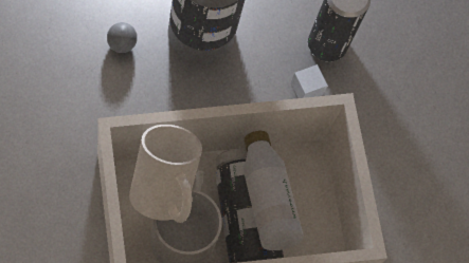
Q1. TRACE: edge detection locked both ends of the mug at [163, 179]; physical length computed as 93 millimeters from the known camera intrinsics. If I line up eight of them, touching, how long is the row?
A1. Going by the figure you gave, it's 744 millimeters.

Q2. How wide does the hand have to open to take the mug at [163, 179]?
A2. 57 millimeters wide.

